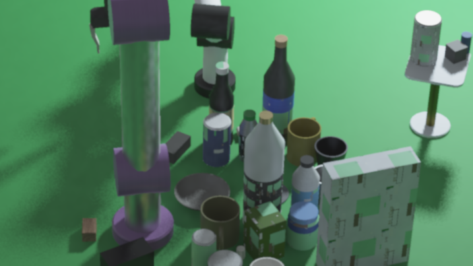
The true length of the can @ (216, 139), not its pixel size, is 0.13 m.
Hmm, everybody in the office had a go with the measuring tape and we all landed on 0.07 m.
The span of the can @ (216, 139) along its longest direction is 0.07 m.
